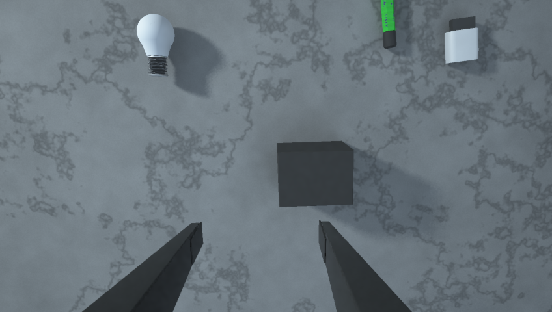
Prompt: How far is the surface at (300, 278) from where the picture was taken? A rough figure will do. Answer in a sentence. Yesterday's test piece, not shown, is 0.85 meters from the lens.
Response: Relative to the camera, the surface at (300, 278) sits at a depth of 0.28 meters.

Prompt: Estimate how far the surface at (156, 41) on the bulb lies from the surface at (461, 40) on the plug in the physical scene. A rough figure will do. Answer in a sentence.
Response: Between the surface at (461, 40) on the plug and the surface at (156, 41) on the bulb, the distance is 0.22 meters.

